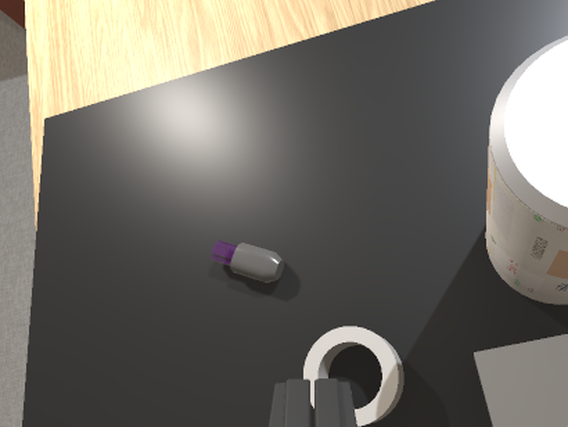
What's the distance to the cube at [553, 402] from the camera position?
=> 18.5 cm.
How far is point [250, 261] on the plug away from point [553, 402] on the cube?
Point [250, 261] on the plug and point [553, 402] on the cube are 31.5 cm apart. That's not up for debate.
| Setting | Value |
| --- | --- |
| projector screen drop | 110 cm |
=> 31.5 cm.
